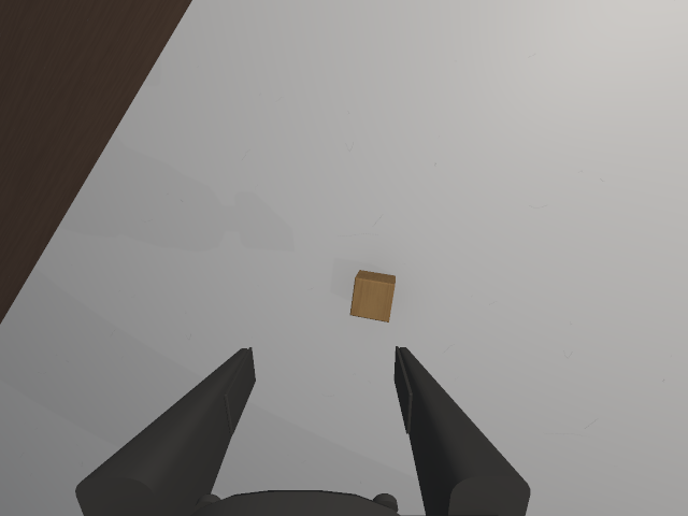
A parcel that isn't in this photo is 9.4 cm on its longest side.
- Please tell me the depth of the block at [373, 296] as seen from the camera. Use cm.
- 21.5 cm
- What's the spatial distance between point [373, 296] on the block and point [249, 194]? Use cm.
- 13.7 cm
